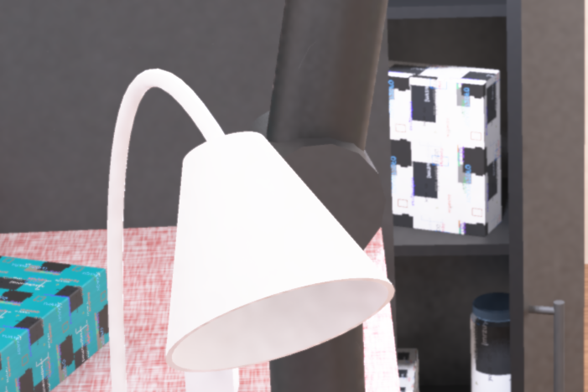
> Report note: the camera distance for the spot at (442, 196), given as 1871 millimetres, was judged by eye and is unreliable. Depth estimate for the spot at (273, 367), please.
1268 millimetres
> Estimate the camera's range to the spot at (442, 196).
2561 millimetres
